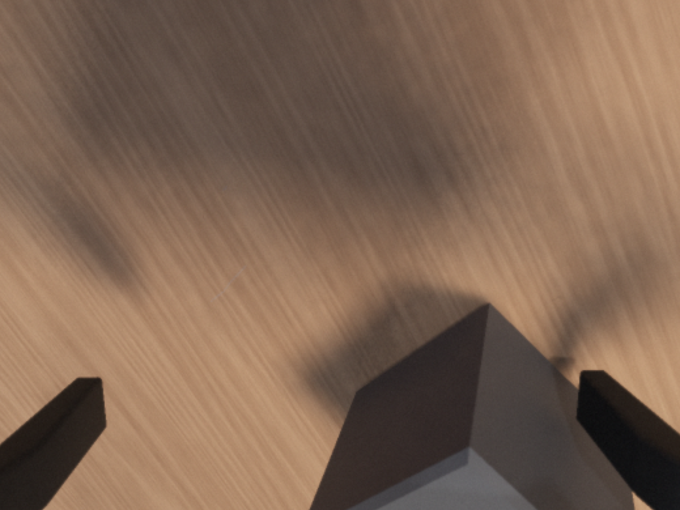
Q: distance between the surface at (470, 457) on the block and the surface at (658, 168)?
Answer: Roughly 0.059 m.
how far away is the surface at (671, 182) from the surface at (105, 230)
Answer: Roughly 0.125 m.
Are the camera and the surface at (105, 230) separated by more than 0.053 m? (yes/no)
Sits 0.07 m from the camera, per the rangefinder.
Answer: Yes.
